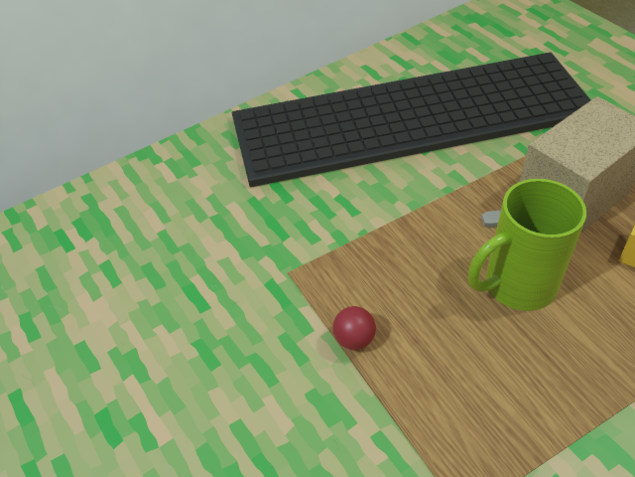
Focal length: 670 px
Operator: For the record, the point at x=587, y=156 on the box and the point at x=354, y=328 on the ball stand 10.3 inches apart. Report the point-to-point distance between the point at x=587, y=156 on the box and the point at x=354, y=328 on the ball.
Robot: 10.3 inches.
